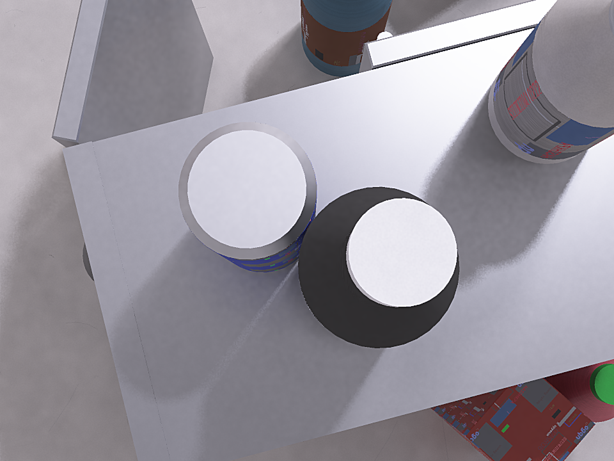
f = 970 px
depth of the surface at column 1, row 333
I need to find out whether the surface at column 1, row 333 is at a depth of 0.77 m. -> 0.91 m
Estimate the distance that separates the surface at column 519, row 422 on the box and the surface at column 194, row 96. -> 0.393 m
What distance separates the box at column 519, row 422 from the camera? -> 0.686 m
